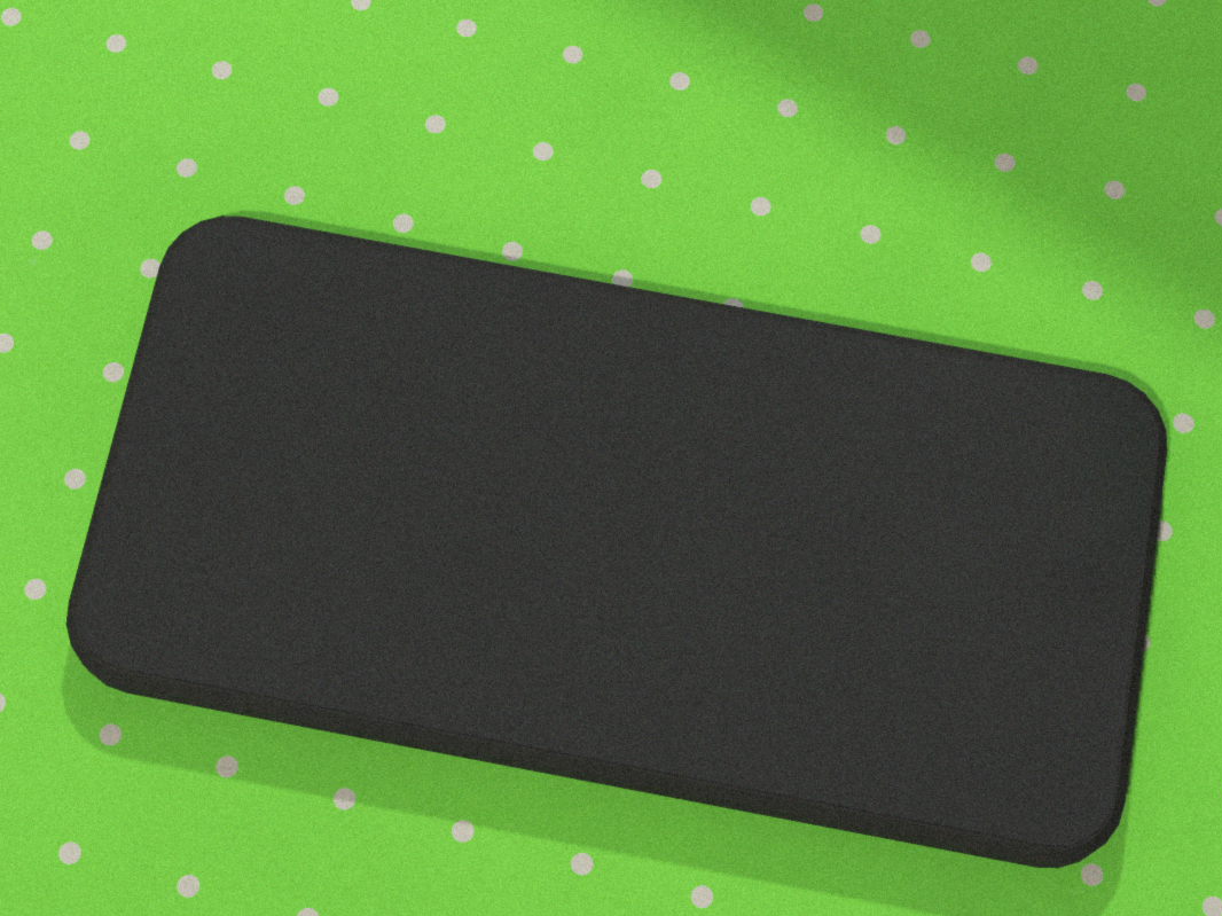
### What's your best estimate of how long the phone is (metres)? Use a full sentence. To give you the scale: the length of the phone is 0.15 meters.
The longest visible dimension of the phone is 0.15 meters.

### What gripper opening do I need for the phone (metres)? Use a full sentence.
The physical width of the phone comes out to 0.073 meters.

